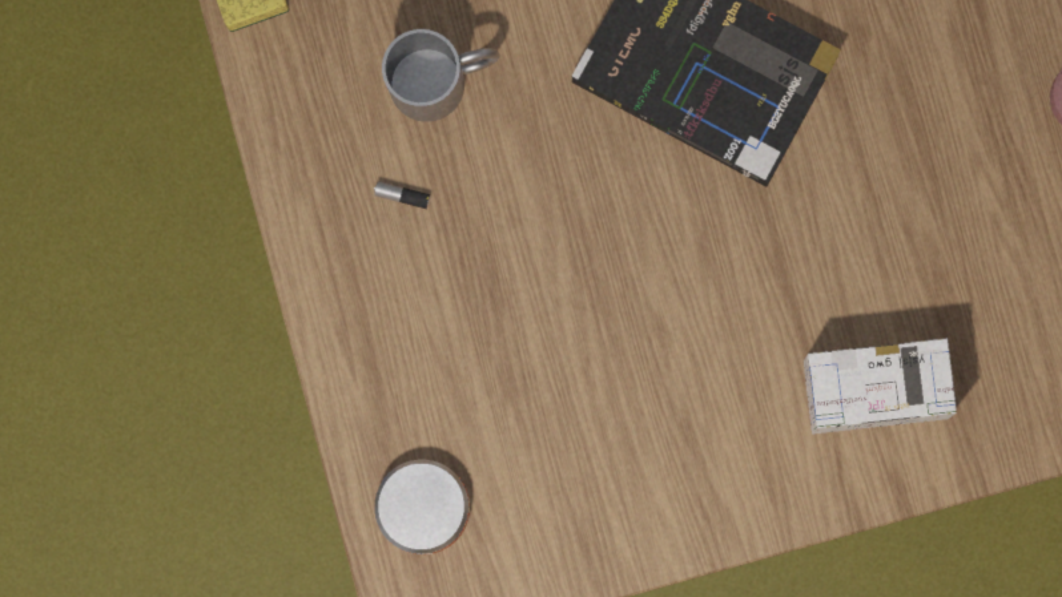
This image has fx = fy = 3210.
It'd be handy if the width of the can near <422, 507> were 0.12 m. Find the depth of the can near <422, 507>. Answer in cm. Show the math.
Actual size ~ 8.5 cm
Edge pixels: (374, 507), (469, 507)
Size in pixels = 469 - 374 = 95 px
Depth = focal length * actual size / size in pixels = 3210 * 8.5 / 95 = 287.2 cm
